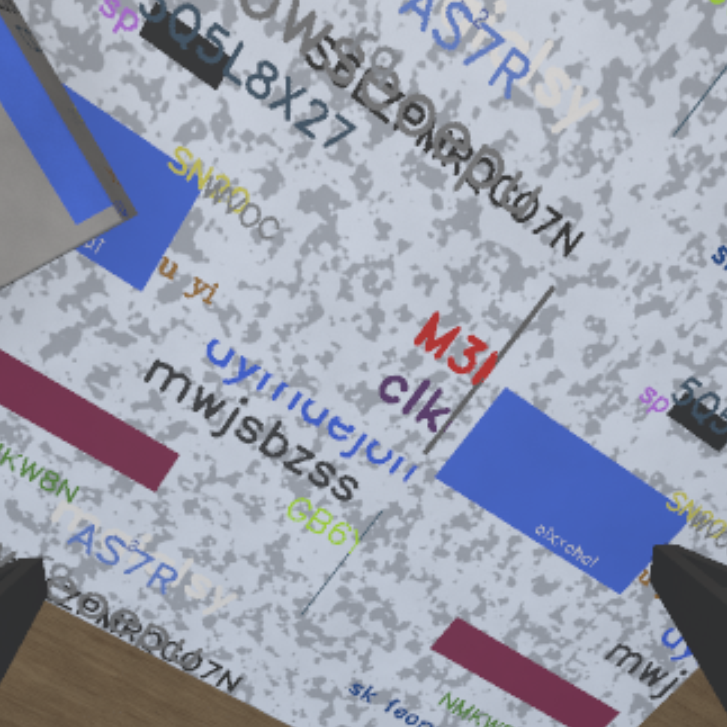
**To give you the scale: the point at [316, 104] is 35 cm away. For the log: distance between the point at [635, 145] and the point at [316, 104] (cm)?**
15 cm

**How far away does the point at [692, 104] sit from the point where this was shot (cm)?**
36 cm

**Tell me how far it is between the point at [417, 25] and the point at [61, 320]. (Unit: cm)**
21 cm

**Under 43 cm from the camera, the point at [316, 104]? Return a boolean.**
True

